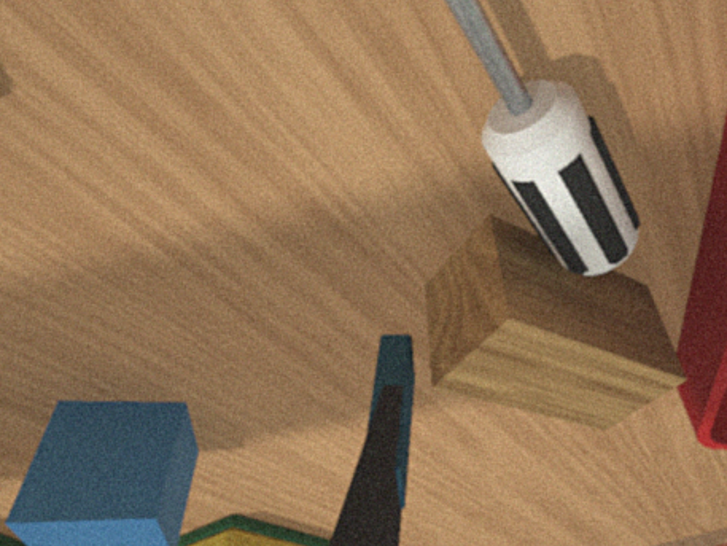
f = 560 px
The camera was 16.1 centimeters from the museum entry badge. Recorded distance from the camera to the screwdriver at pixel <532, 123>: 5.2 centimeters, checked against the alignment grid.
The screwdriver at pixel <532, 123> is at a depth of 5.2 centimeters.
